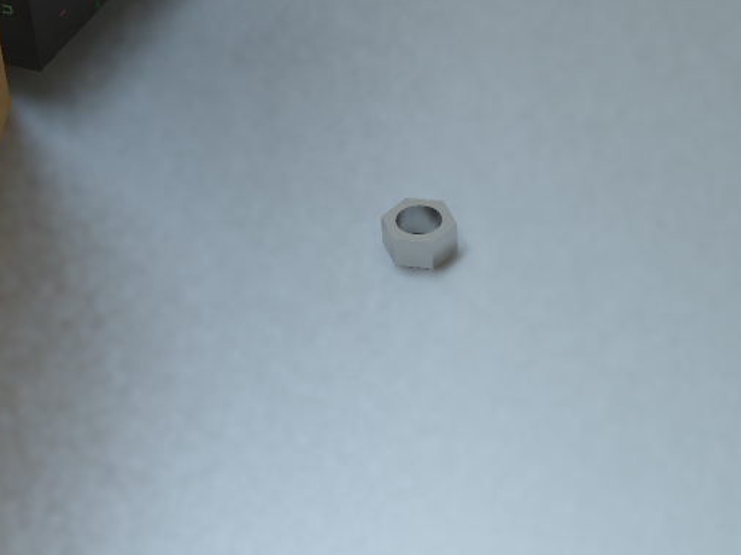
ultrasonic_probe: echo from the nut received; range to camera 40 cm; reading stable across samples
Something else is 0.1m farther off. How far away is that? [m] 0.5
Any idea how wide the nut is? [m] 0.014
